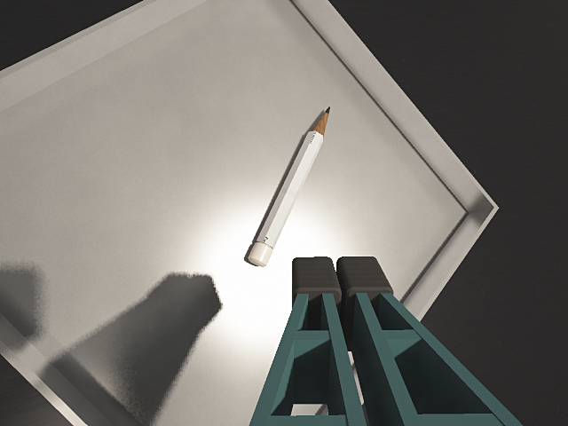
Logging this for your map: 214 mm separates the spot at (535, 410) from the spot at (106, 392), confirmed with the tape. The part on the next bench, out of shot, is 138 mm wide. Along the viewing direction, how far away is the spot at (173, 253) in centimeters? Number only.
13.8
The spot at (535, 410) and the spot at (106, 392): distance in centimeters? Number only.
21.4
